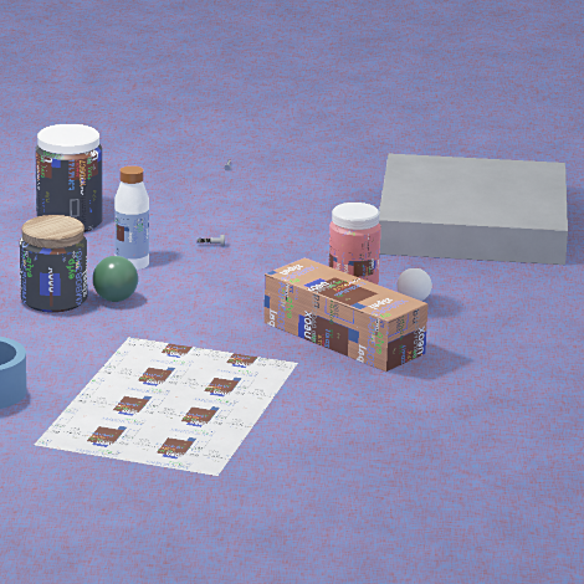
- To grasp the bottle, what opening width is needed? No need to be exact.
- I'd say 4 cm.
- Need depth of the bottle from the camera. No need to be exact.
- About 302 cm.
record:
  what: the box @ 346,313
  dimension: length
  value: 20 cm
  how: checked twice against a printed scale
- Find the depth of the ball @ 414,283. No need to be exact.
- The depth is 281 cm.
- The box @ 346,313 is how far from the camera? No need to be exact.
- Depth: 267 cm.
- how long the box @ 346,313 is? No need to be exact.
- From what you told me, 20 cm.
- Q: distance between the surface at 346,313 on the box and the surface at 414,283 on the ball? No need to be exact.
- It comes to 16 cm.
